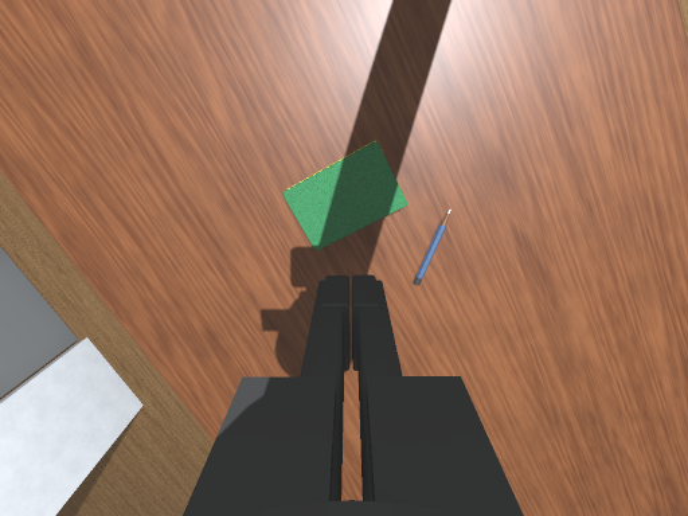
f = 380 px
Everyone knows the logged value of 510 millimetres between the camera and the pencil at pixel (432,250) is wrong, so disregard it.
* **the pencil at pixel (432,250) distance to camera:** 425 millimetres.
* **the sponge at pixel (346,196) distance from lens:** 391 millimetres.
